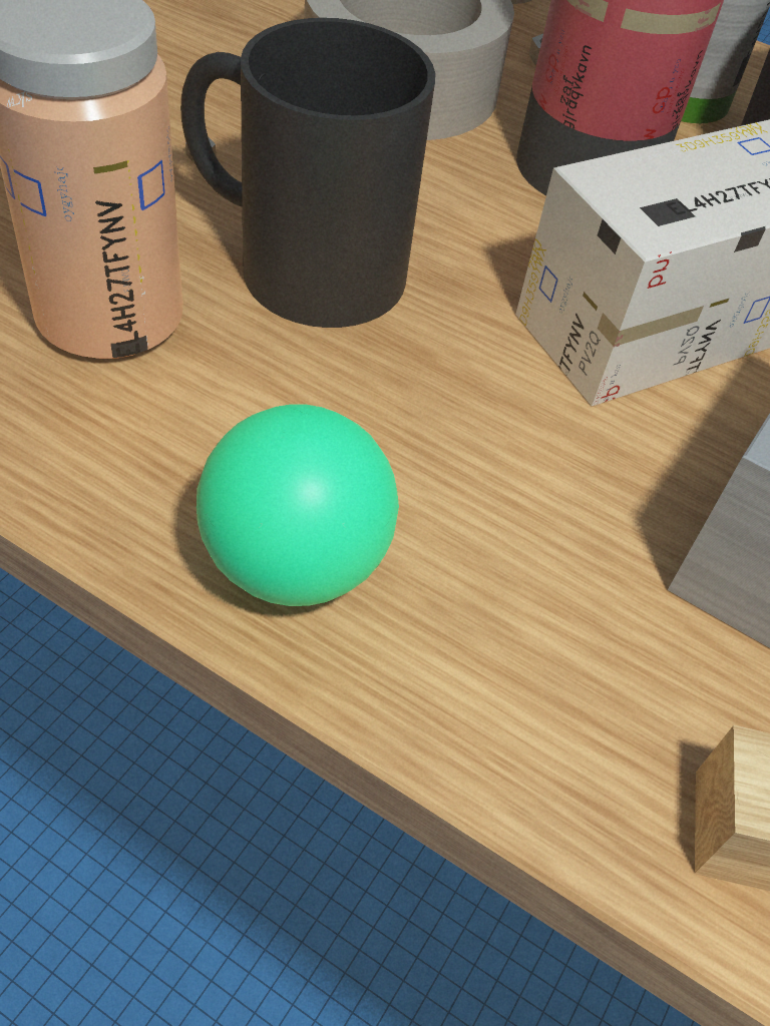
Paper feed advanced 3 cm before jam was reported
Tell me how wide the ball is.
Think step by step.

Depth ≈ 32.8 cm
Edge pixels: (213, 448), (381, 560)
Size in pixels = √((381 - 213)² + (560 - 448)²) = 202 px
Focal length ≈ 1030 px
Physical size = depth × size in pixels / focal length = 32.8 × 202 / 1030 = 6.4 cm
